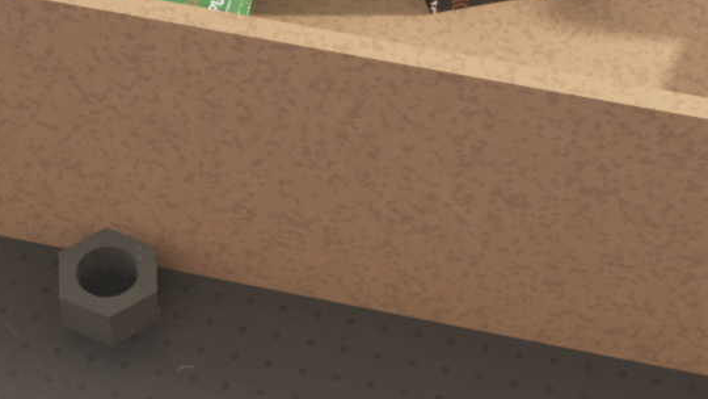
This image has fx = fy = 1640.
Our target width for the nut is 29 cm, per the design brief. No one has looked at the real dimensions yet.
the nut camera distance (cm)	55.6
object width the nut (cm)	3.2
